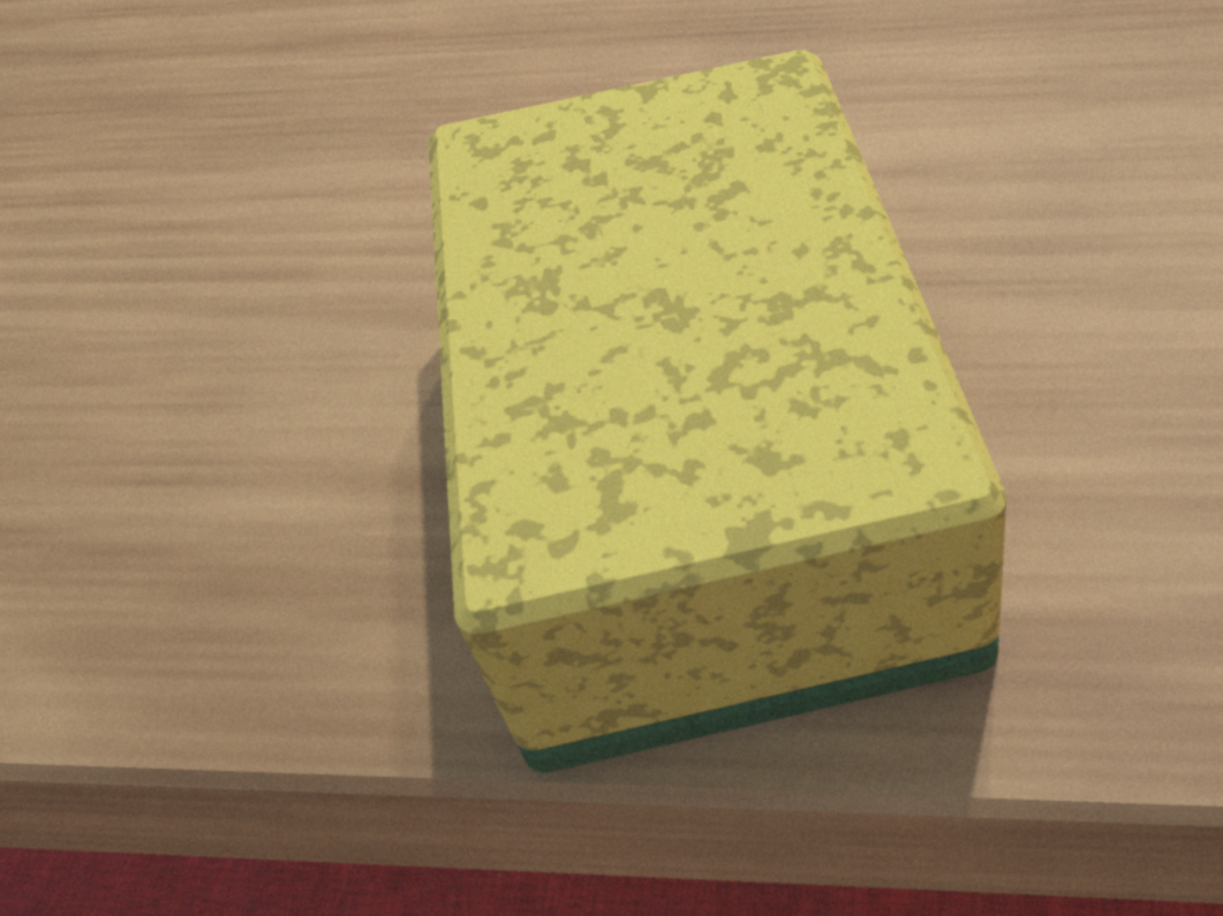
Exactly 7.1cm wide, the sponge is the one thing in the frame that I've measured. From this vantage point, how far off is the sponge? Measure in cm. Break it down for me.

Physical size = 7.1 cm (as stated)
Endpoints: (447, 460), (942, 345)
Size in the image = sqrt((942 - 447)^2 + (460 - 345)^2) = 508 px
Focal length: about 1340 px
Distance from the camera = focal length * physical size / size in the image = 1340 * 7.1 / 508 = 18.7 cm
